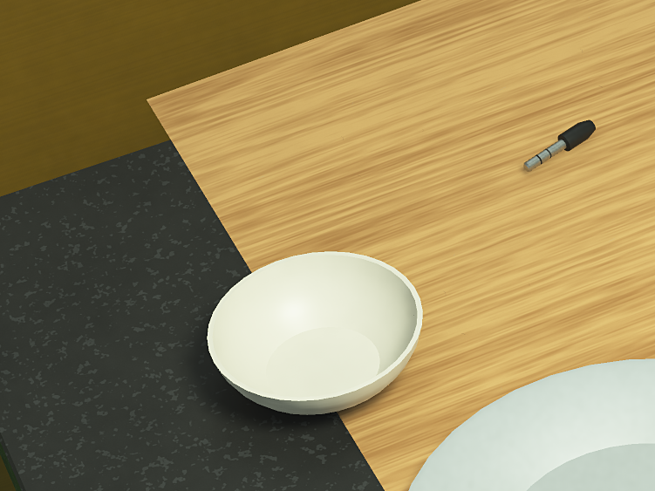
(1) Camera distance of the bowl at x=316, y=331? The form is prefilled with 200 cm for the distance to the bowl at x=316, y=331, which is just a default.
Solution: It's roughly 249 cm from the lens.
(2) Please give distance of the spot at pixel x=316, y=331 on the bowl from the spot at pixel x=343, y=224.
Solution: My estimate is 10 cm.
